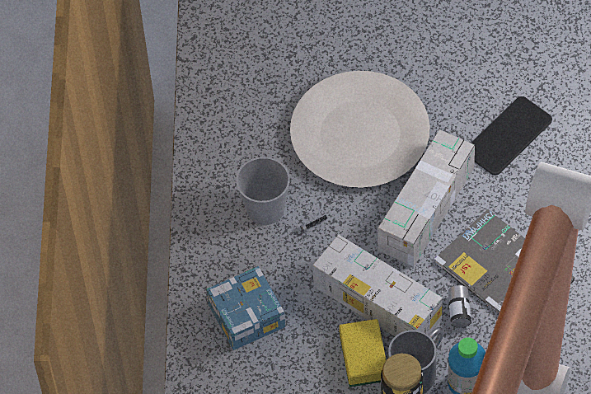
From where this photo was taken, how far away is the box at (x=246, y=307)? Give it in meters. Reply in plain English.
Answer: The box at (x=246, y=307) sits 4.2 m from the camera.
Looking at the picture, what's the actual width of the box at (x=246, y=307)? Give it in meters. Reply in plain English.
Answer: Width-wise, the box at (x=246, y=307) comes in at 0.1 m.
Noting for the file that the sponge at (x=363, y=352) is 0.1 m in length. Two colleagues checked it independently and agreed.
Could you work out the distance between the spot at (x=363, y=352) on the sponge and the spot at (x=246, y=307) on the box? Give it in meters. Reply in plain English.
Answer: From the spot at (x=363, y=352) on the sponge to the spot at (x=246, y=307) on the box it is 0.2 m.
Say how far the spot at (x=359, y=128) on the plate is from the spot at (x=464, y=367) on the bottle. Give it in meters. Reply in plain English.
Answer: In the real scene, the spot at (x=359, y=128) on the plate and the spot at (x=464, y=367) on the bottle are separated by 0.5 m, point to point.
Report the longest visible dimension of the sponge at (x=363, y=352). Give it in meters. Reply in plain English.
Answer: The longest visible dimension of the sponge at (x=363, y=352) is 0.1 m.
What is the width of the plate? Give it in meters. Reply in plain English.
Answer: The physical width of the plate comes out to 0.2 m.
